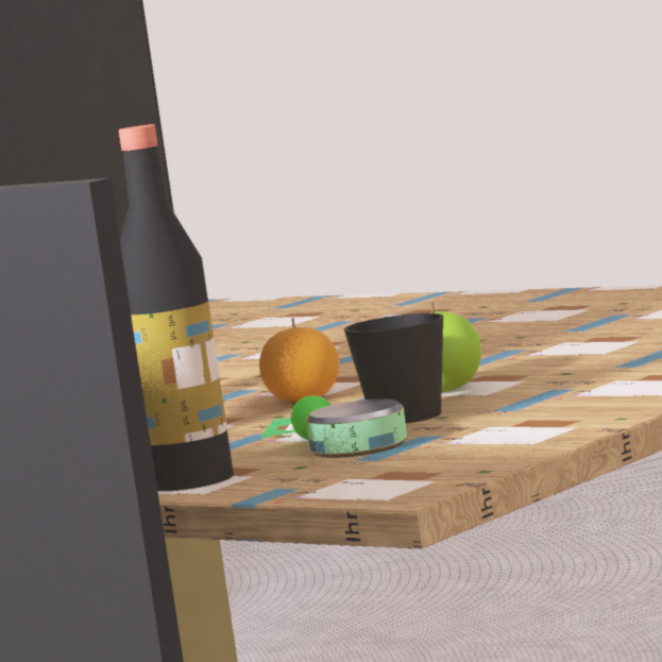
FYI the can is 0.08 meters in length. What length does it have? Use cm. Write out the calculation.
Real size ≈ 8.0 cm (as stated)
No estimate is needed, so the answer is 8.0 cm.
